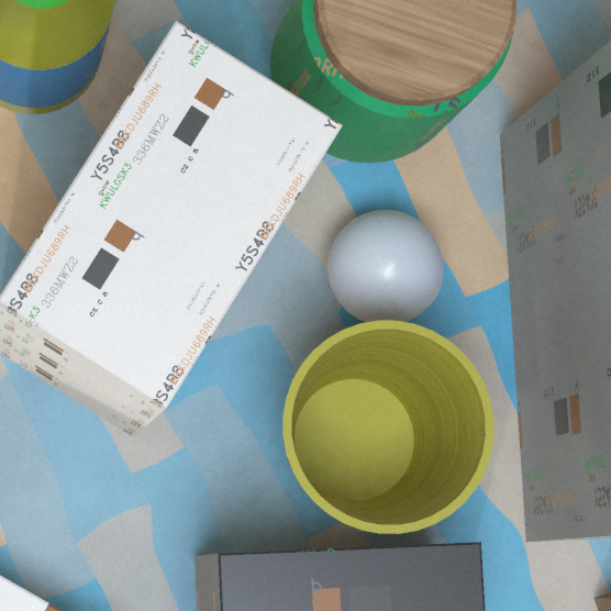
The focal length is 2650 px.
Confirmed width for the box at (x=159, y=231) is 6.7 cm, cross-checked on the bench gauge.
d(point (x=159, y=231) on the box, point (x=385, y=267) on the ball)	17.1 cm
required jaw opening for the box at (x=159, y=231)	6.7 cm
